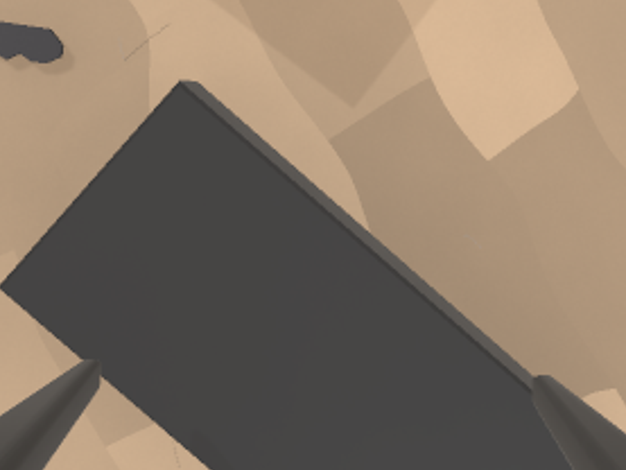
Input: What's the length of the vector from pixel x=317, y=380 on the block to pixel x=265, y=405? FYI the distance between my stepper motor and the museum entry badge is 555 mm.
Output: 10 mm.
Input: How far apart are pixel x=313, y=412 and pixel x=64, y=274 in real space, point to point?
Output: 51 mm.
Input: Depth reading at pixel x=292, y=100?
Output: 210 mm.
